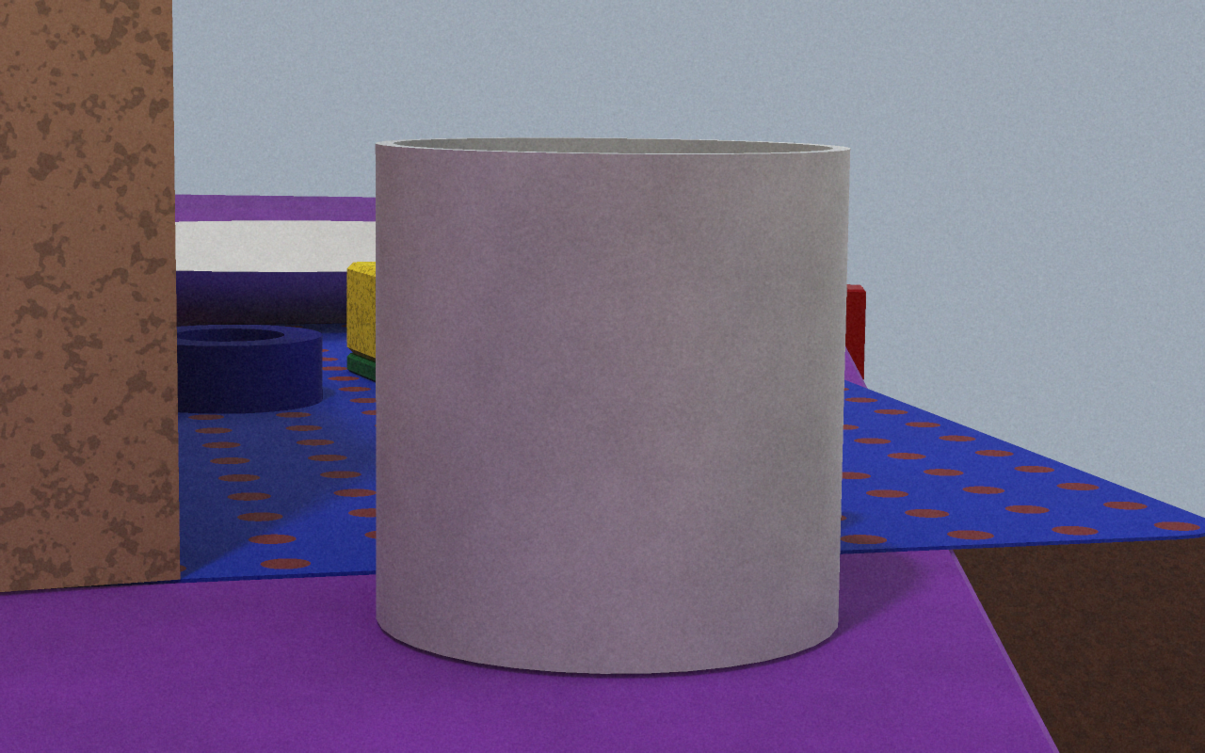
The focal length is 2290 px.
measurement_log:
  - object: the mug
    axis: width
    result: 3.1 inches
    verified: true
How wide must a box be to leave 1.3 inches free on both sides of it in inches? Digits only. 5.7
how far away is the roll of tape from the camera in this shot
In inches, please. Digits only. 24.9
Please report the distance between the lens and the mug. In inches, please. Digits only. 14.1
